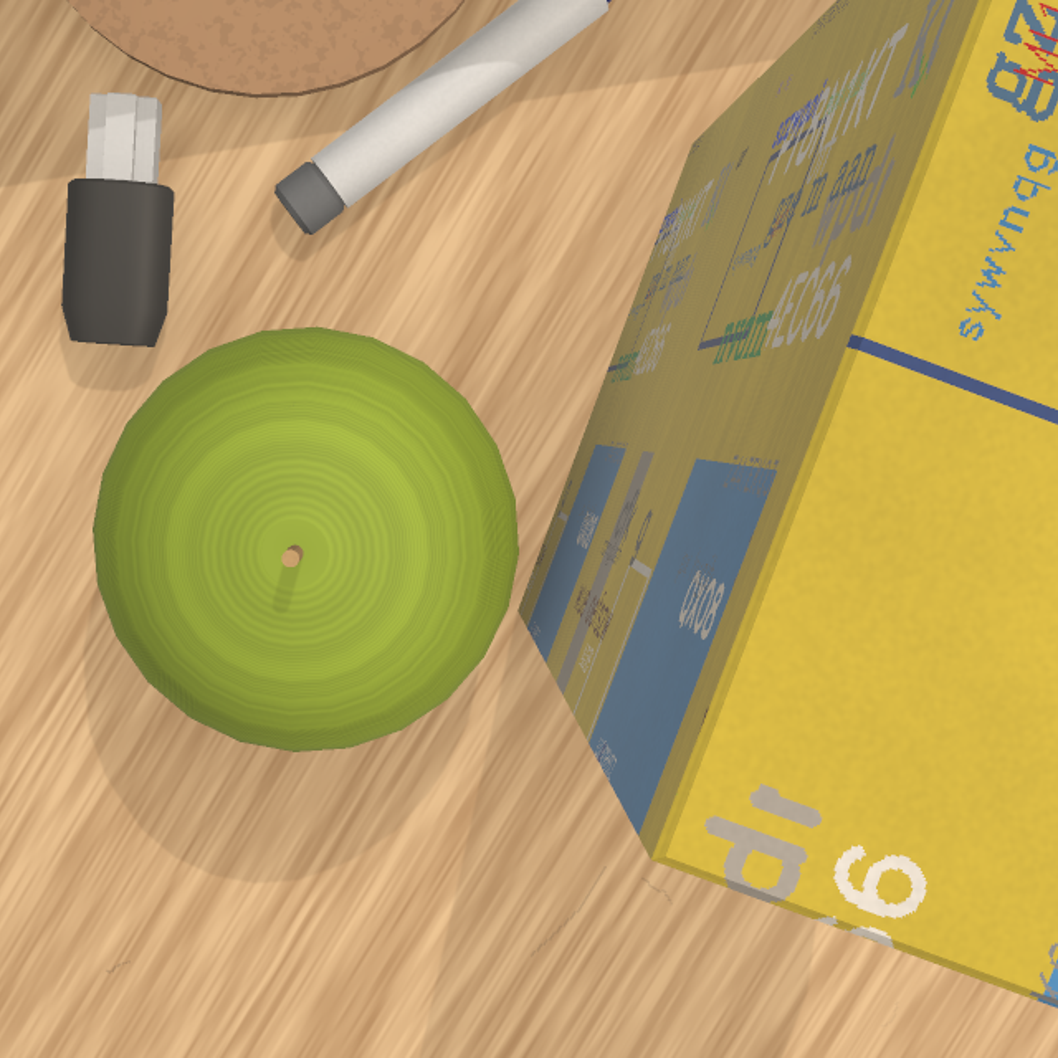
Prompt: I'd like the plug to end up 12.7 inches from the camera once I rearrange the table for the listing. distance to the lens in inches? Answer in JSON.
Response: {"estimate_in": 12.5}

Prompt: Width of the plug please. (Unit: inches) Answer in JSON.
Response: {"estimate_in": 0.7}

